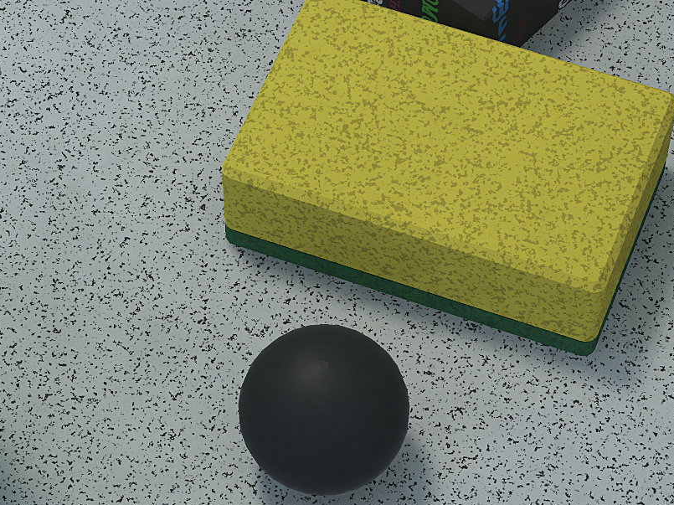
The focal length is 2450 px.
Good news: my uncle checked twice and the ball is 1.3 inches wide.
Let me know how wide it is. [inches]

1.3

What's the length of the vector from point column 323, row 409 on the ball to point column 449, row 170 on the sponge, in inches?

2.6

